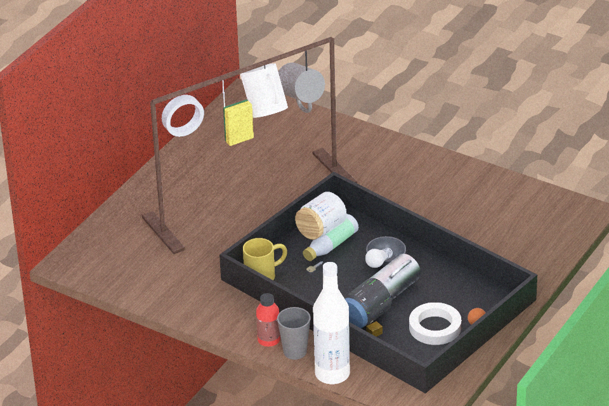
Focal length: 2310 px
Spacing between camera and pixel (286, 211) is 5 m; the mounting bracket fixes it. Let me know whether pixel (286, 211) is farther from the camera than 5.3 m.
no
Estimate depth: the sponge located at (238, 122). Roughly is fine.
5 m
